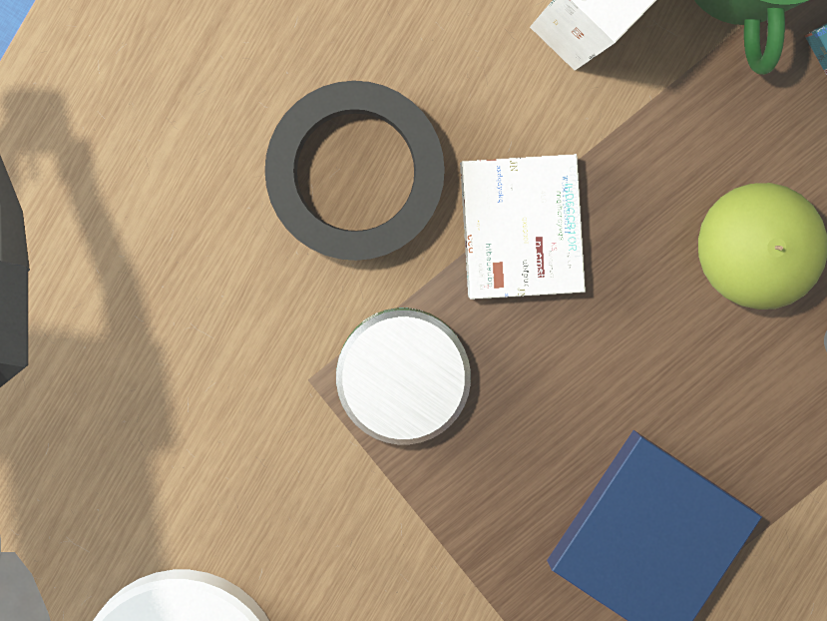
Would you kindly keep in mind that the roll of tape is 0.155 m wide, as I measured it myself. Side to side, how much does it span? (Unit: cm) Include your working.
Physical size = 15.5 cm (as stated)
There's nothing to calculate: the width is 15.5 cm.
